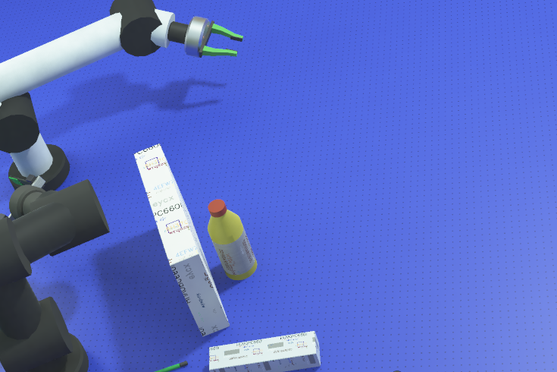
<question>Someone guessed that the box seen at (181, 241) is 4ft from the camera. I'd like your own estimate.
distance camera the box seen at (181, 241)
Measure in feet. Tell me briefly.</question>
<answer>Estimated at 6ft.</answer>
